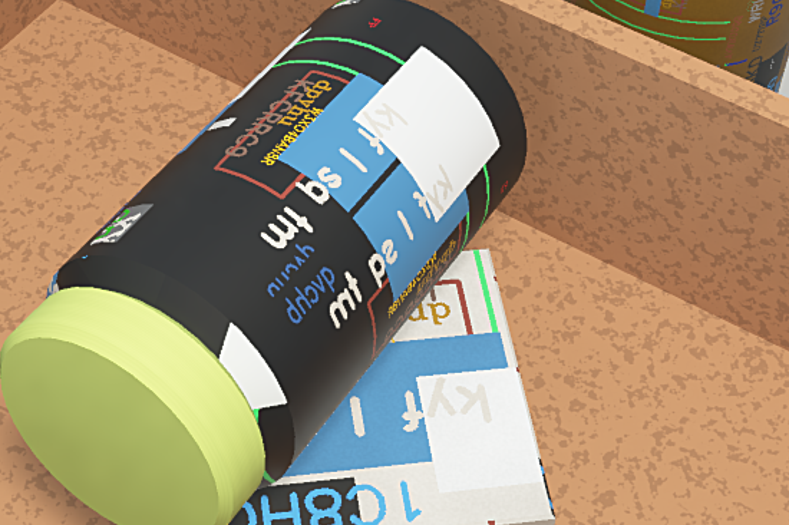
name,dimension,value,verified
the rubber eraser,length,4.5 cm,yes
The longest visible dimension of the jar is 13.2 cm.
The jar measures 6 cm across.
